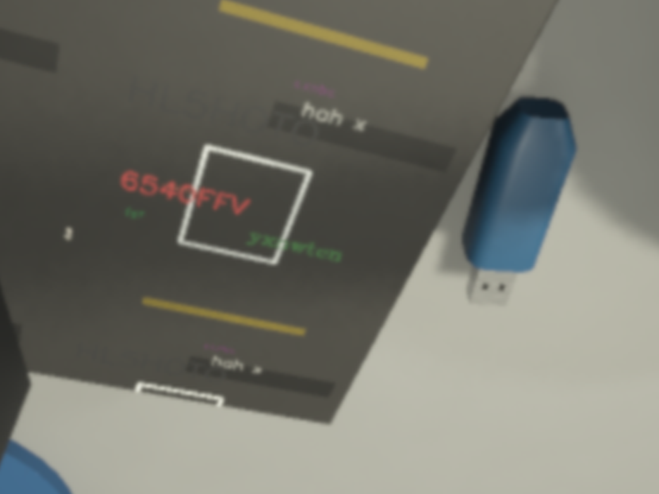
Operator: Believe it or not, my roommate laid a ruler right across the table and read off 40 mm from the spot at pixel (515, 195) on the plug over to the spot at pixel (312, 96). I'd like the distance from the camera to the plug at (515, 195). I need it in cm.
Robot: 10.4
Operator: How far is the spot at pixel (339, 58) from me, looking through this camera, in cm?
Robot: 7.4
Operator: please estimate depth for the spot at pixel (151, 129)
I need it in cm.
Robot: 8
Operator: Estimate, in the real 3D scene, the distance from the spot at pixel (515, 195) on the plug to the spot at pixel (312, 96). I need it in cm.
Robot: 4
